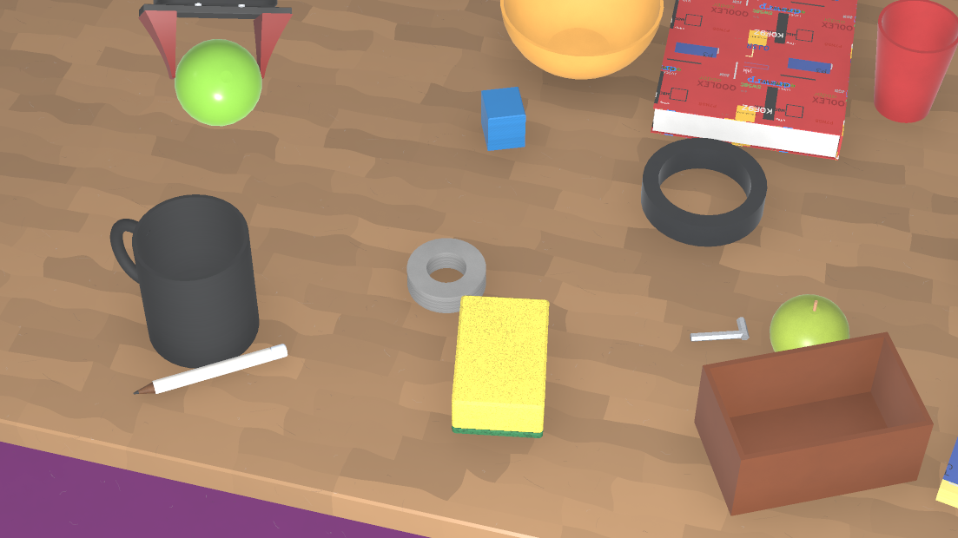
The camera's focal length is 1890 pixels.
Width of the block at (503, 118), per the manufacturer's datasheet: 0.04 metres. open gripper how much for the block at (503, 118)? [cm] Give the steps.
True size = 4.0 cm (given)
So the width is 4.0 cm.
